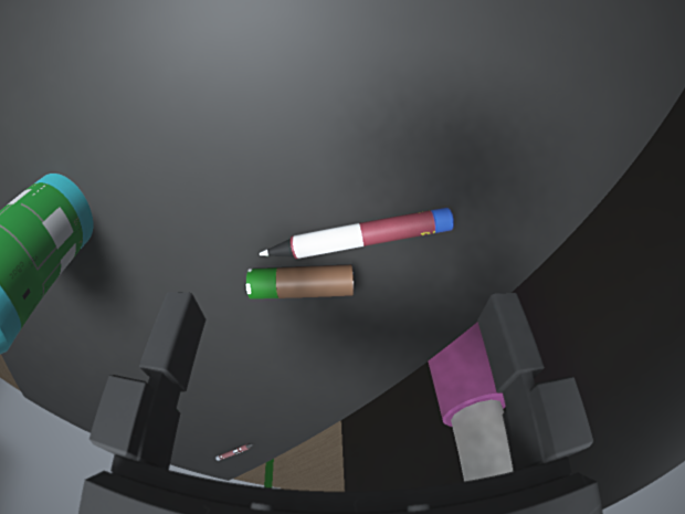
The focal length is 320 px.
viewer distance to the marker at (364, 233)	0.189 meters
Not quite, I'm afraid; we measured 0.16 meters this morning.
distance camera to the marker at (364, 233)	0.16 meters
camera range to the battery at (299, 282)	0.171 meters
